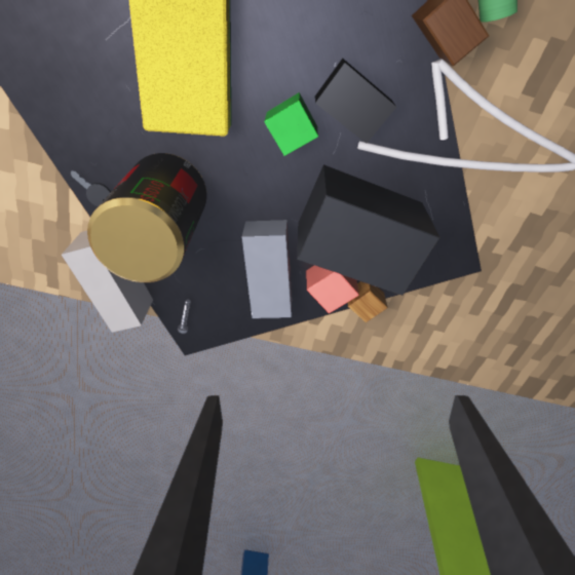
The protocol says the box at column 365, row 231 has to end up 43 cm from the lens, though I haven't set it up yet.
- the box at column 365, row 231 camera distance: 38.3 cm
